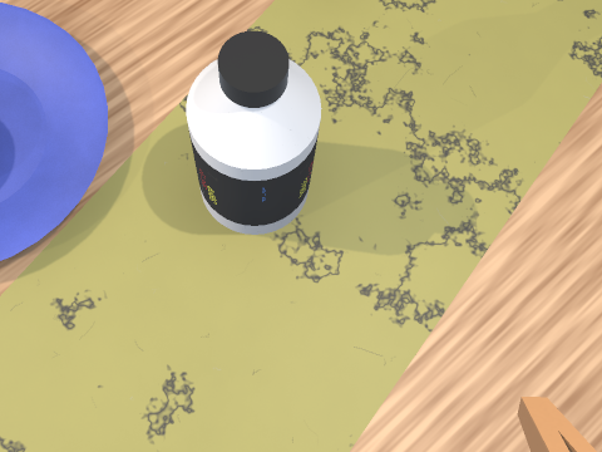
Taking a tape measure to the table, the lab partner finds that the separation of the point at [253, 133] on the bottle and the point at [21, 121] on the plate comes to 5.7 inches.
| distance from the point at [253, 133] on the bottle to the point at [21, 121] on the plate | 5.7 inches. |
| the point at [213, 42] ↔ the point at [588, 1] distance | 7.9 inches. |
